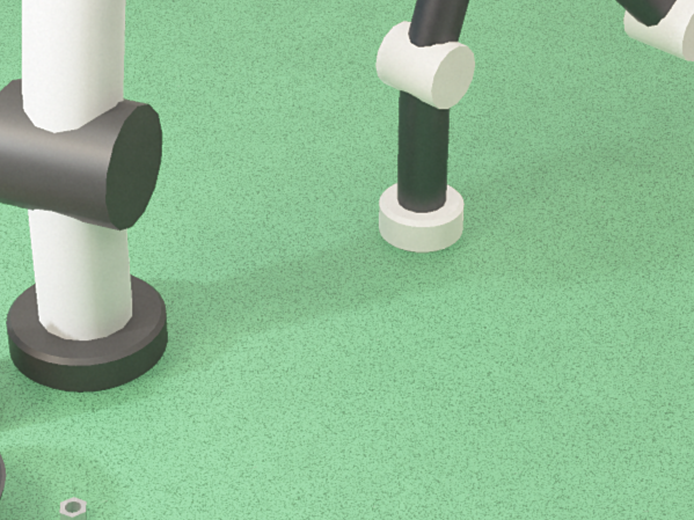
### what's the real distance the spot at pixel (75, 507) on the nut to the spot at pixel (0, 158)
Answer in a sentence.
They're about 0.27m apart.

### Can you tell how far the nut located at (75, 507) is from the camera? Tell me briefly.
Close to 1.53m.

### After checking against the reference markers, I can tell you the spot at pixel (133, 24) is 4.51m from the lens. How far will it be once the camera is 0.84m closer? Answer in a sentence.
That would be 3.67m.

